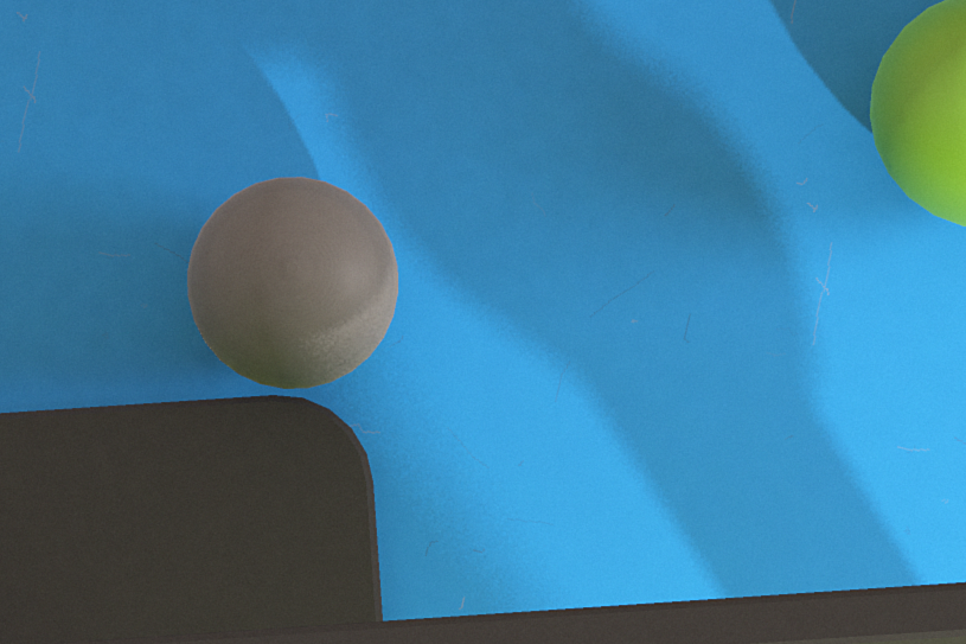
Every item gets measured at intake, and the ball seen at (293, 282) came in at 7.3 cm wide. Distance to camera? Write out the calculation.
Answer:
Physical size = 7.3 cm (your figure)
Opposite edges: (187, 282), (397, 282)
Apparent size = 397 - 187 = 210 px
Focal length: about 3680 px
Depth = focal length * physical size / apparent size = 3680 * 7.3 / 210 = 127.9 cm
